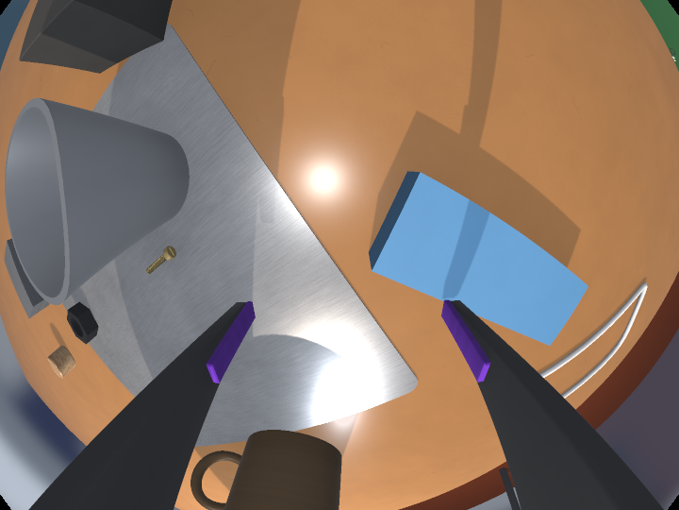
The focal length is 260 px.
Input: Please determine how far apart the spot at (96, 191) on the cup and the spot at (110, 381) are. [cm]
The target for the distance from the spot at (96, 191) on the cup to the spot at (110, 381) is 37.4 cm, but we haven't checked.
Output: 29 centimeters
